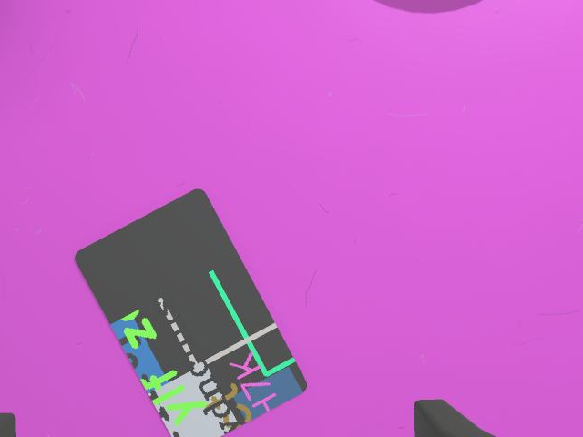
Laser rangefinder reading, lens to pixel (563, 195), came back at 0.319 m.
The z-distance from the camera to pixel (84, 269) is 0.304 m.
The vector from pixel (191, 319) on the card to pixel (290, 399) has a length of 0.061 m.
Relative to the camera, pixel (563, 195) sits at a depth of 0.319 m.
